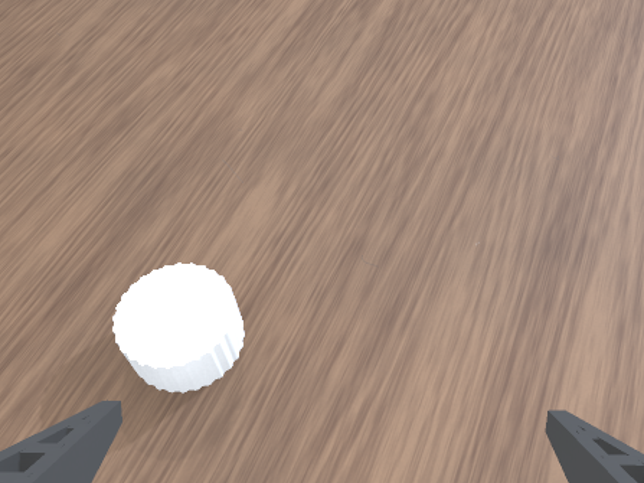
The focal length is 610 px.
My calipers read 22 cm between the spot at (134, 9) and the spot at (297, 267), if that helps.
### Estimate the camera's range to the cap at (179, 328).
approx. 21.1 cm

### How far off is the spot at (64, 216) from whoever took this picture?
approx. 27.4 cm

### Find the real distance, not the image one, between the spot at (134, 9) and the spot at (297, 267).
22 cm

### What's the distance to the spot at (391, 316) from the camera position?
approx. 23.1 cm

